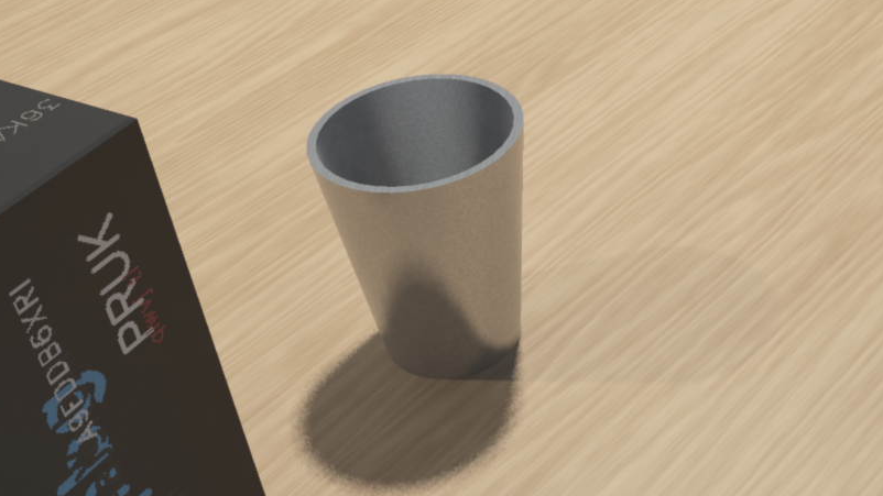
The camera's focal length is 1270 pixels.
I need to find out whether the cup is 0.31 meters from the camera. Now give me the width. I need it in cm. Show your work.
Distance from the camera ≈ 40.0 cm
Endpoints: (336, 225), (521, 227)
Apparent size = √((521 − 336)² + (227 − 225)²) = 185 px
Physical size = distance from the camera × apparent size ÷ focal length = 40.0 × 185 ÷ 1270 = 5.8 cm
